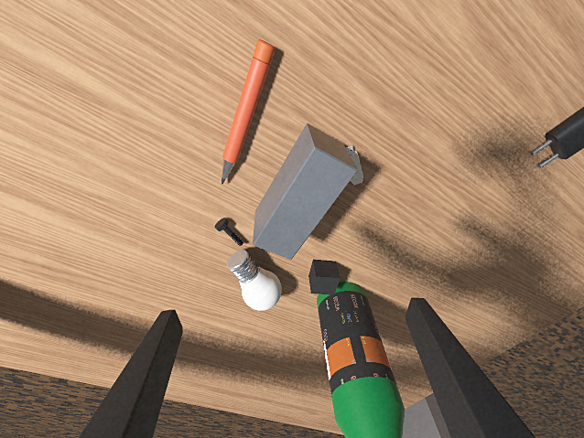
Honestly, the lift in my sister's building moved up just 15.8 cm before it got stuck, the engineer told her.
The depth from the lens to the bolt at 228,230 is 30 cm.
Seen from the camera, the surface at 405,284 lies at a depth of 37.8 cm.
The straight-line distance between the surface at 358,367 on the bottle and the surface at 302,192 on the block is 18 cm.
